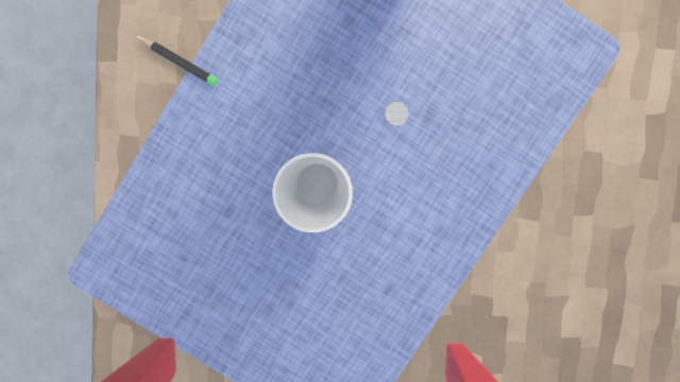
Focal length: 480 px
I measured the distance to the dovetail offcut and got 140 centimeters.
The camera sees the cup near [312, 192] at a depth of 50.4 centimeters.
